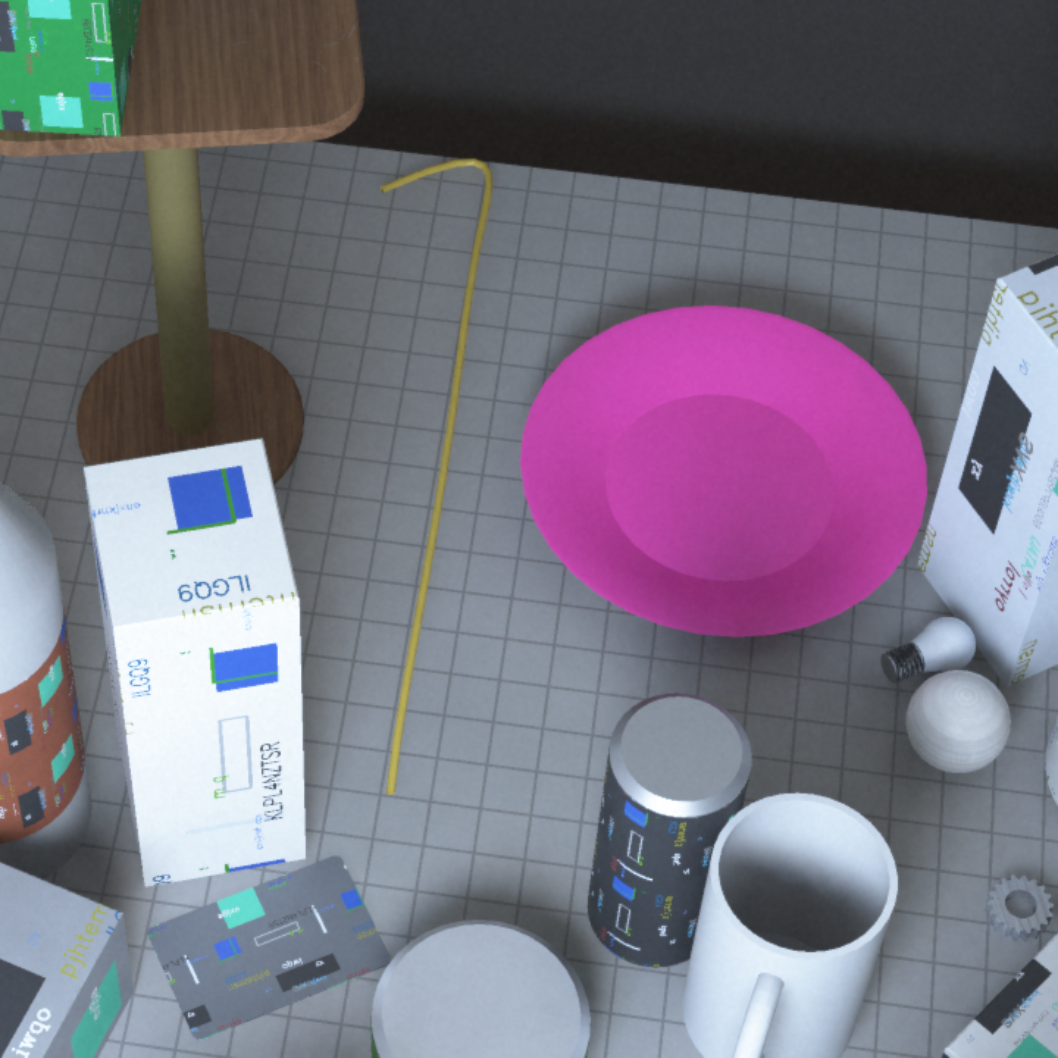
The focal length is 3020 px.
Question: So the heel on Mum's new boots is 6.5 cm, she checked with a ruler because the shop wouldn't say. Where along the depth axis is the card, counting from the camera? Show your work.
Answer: True span ≈ 8.5 cm
Edge pixels: (171, 985), (365, 907)
Span in the image = √((365 − 171)² + (985 − 907)²) = 209 px
Distance = focal length × true span / span in the image = 3020 × 8.5 / 209 = 122.8 cm
